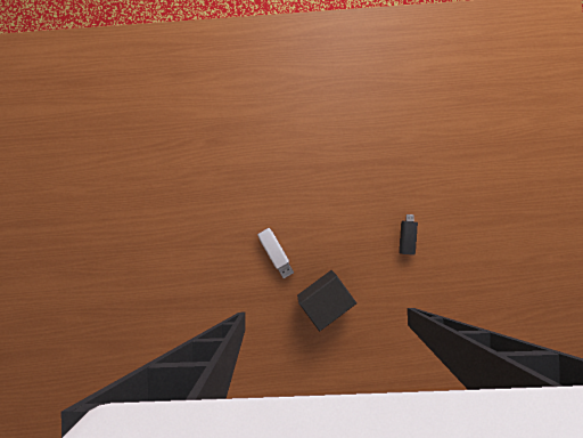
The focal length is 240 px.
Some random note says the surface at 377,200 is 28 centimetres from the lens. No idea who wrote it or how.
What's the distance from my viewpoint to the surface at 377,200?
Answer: 25.1 centimetres.
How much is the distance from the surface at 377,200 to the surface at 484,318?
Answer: 16.6 centimetres.
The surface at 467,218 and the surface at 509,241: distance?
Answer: 5.1 centimetres.
